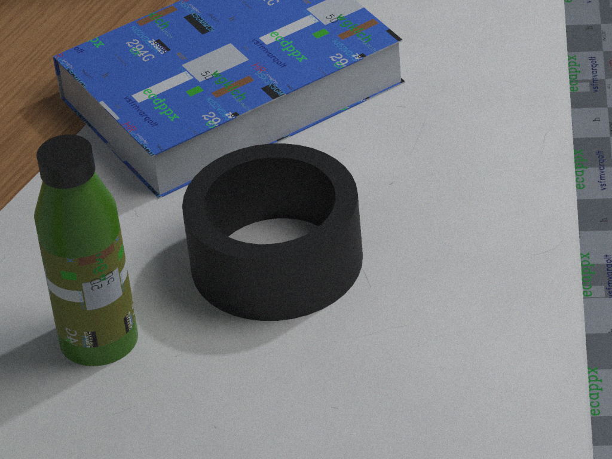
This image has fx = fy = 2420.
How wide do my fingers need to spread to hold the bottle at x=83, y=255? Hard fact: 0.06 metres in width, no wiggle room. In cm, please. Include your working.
True size = 6.0 cm, as given
There's nothing to calculate: the width is 6.0 cm.
